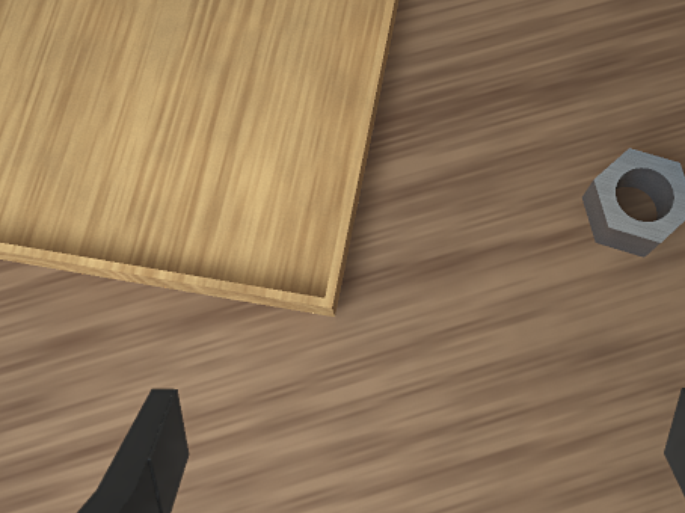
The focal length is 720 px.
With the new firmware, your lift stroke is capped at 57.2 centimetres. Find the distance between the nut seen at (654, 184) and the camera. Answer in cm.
about 31 centimetres

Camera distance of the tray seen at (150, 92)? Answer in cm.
about 34.7 centimetres

